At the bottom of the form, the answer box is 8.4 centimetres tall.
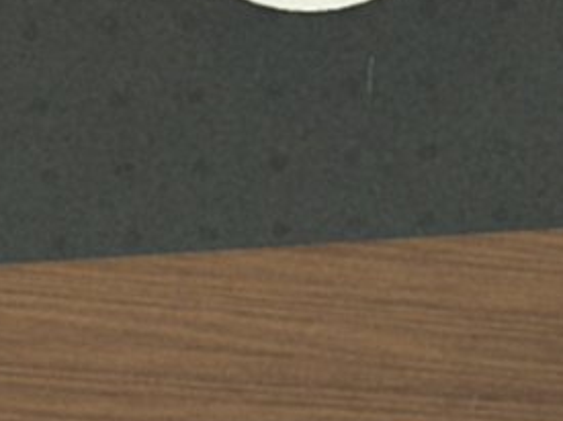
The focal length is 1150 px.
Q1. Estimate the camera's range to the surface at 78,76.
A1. 41.8 centimetres

